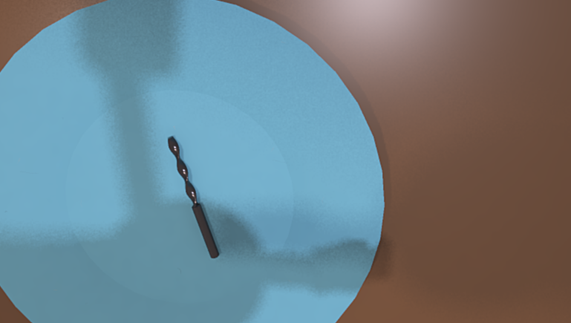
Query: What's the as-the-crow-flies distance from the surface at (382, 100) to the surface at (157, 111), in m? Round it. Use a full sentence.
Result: Between the surface at (382, 100) and the surface at (157, 111), the distance is 0.11 m.
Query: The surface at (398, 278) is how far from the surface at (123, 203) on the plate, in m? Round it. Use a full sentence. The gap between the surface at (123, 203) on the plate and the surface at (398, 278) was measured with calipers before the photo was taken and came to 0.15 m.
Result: The straight-line distance between the surface at (123, 203) on the plate and the surface at (398, 278) is 0.15 m.
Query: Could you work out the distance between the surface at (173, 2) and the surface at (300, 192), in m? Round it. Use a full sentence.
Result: The 3D distance between the surface at (173, 2) and the surface at (300, 192) comes to 0.11 m.
